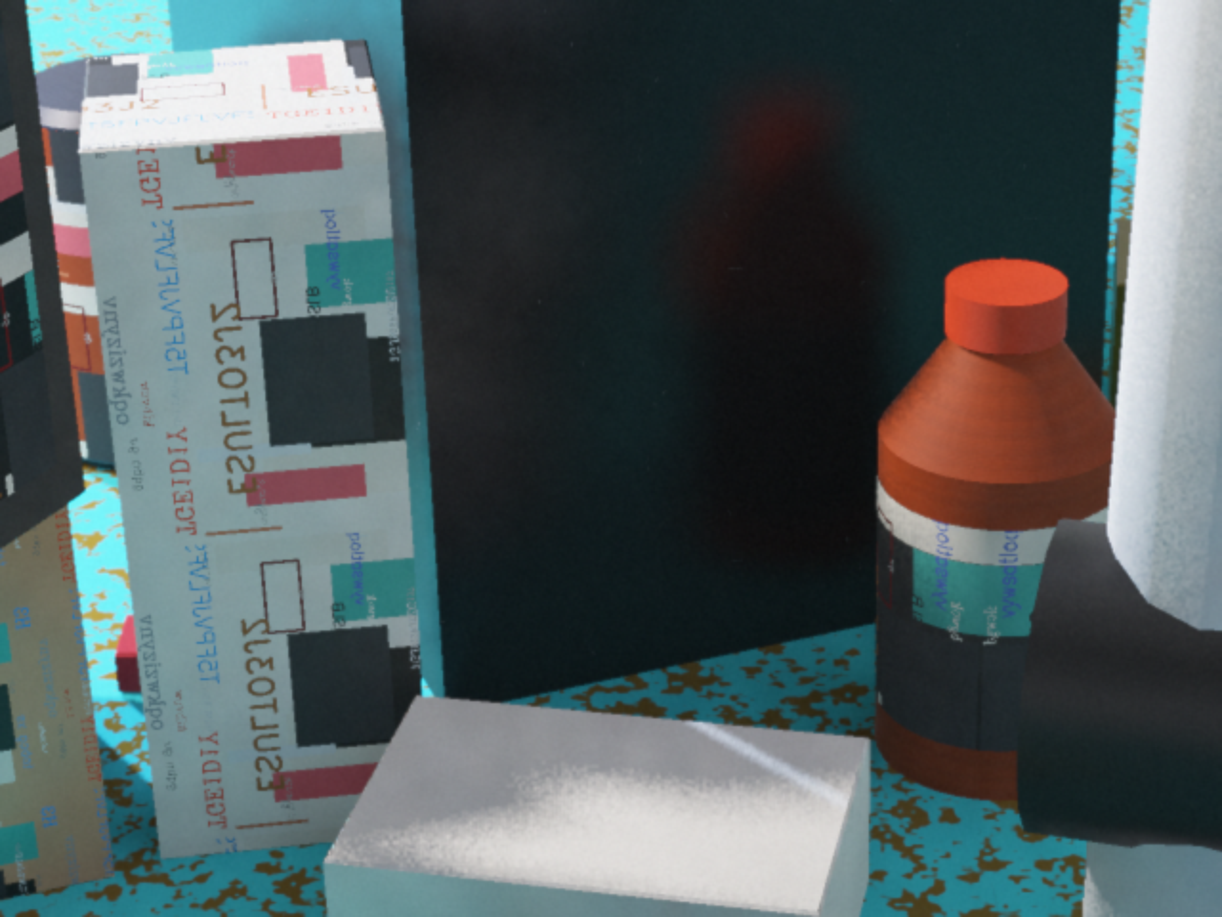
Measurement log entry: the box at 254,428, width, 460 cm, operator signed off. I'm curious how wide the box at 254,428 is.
About 6.9 cm, going by the photo. Is 460 cm a typo?

